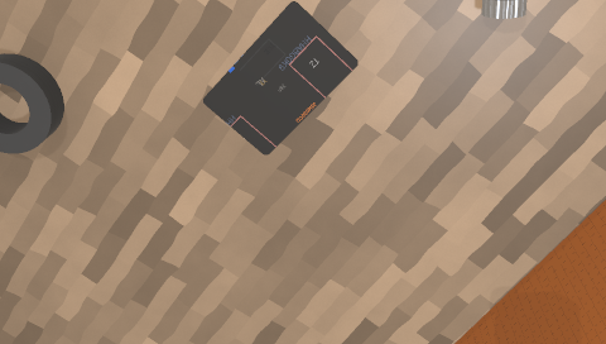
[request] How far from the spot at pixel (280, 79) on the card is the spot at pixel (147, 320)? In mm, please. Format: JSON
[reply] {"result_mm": 212}
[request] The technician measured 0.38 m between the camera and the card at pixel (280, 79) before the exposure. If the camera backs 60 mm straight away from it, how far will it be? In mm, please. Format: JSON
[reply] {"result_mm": 440}
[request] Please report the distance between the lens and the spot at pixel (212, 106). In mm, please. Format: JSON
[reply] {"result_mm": 391}
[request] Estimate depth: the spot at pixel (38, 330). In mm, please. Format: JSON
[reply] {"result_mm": 475}
